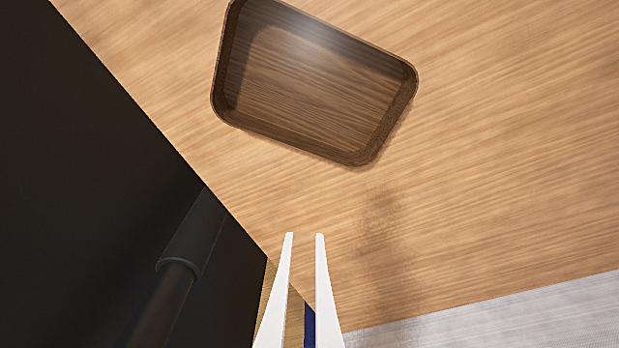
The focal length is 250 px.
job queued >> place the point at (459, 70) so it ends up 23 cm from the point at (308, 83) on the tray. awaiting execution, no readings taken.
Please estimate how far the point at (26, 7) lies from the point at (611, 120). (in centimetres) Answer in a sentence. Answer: Taking depth into account, the point at (26, 7) and the point at (611, 120) are 108.7 cm apart.
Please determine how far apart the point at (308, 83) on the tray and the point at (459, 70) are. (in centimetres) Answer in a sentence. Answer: The segment joining the point at (308, 83) on the tray and the point at (459, 70) has a length of 19.3 cm.
